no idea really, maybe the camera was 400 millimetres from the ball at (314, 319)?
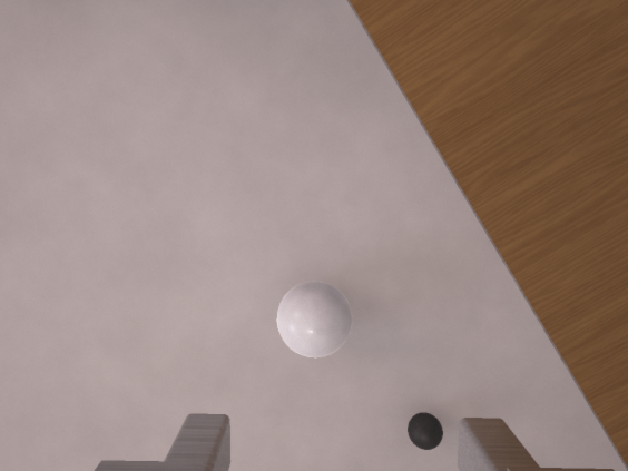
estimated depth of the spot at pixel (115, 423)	393 millimetres
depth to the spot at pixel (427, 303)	376 millimetres
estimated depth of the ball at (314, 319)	321 millimetres
